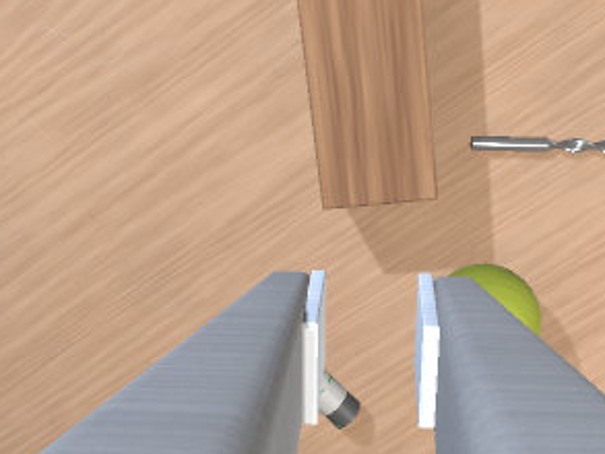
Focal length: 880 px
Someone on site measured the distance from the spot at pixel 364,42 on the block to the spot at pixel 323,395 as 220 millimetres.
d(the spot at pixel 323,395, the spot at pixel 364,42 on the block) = 220 millimetres
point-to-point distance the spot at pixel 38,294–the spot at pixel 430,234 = 237 millimetres
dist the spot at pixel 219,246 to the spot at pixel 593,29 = 244 millimetres
